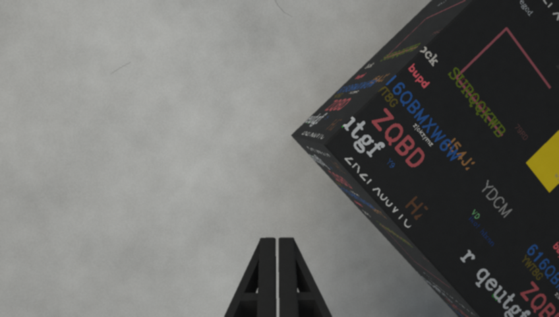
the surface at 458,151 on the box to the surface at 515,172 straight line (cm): 2.8
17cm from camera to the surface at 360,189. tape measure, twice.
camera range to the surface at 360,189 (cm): 17
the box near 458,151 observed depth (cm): 16.4
